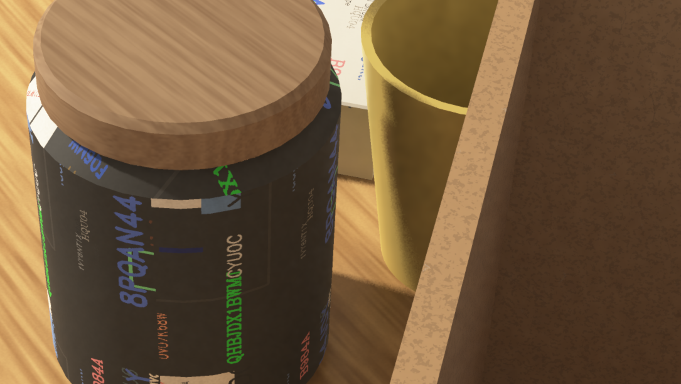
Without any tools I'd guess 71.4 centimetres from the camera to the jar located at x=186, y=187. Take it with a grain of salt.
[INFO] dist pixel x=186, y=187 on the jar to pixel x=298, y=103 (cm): 3.4
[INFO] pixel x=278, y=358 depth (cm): 44.2
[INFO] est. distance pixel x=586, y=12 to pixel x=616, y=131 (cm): 3.4
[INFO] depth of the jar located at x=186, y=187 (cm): 38.9
